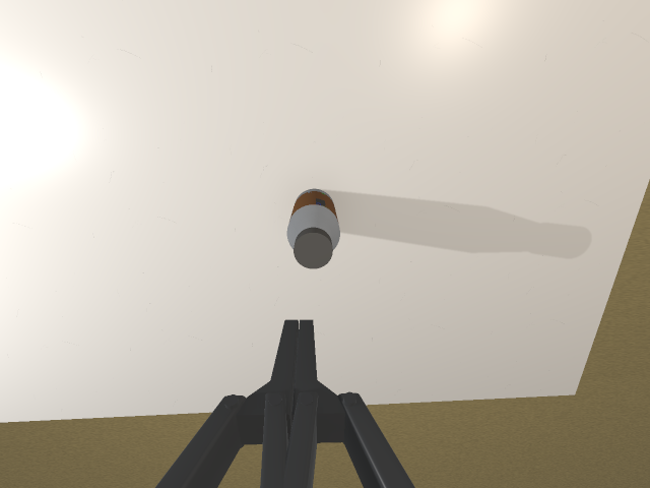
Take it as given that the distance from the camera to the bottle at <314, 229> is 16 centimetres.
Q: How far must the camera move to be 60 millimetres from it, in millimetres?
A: 100 millimetres
